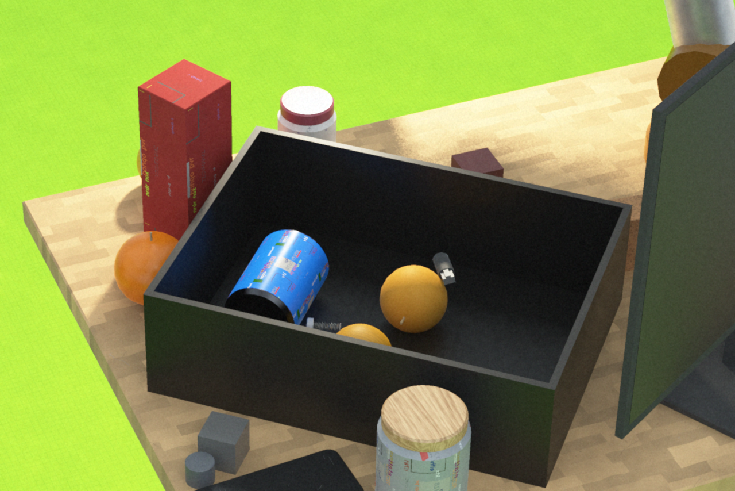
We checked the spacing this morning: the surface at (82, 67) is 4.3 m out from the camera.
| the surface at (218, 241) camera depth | 2.4 m |
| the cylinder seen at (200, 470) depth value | 2.19 m |
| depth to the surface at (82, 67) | 4.3 m |
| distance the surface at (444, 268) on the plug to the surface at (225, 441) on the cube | 0.31 m |
